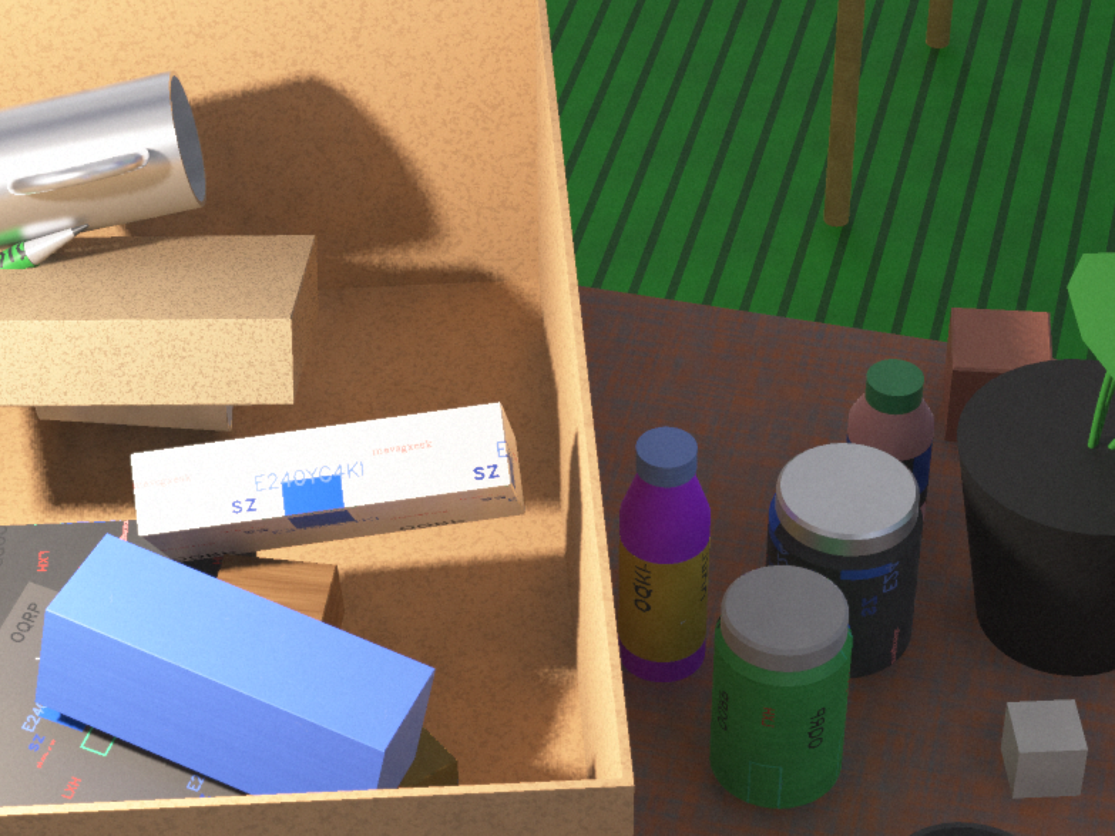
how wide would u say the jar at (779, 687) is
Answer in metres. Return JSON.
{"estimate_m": 0.06}

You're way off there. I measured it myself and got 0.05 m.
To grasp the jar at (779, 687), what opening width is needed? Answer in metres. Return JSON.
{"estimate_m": 0.05}

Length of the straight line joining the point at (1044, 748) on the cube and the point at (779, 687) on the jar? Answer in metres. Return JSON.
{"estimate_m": 0.11}

